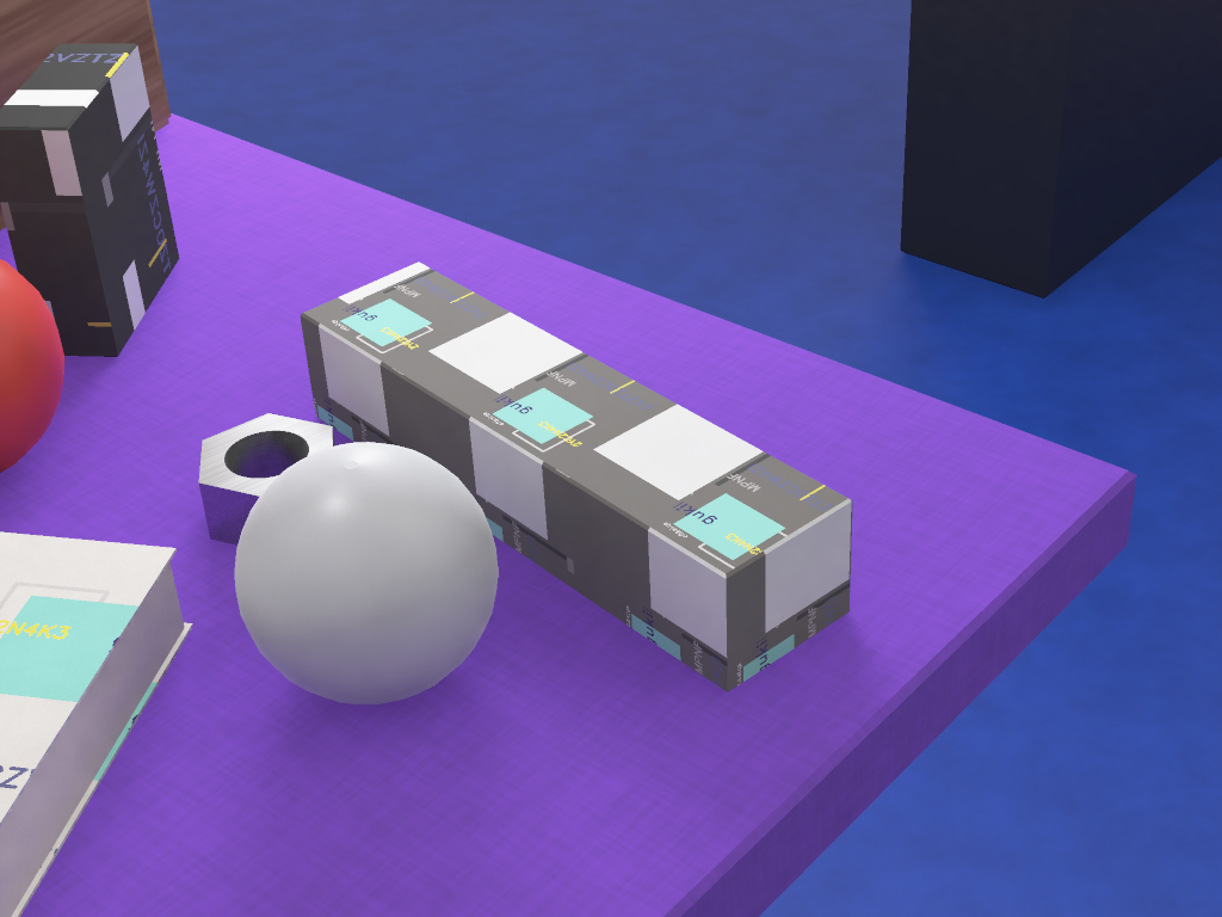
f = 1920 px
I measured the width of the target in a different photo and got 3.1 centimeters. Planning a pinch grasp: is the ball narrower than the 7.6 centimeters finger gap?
Yep.

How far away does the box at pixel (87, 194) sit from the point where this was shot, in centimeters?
62 centimeters.

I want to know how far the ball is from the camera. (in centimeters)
45.8 centimeters.

